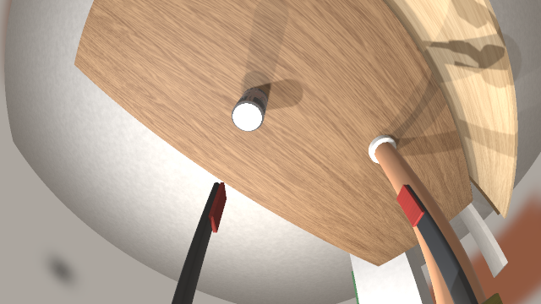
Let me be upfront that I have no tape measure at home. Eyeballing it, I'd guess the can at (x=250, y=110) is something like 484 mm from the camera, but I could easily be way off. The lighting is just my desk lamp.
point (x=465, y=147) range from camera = 640 mm
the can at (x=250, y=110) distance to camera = 376 mm
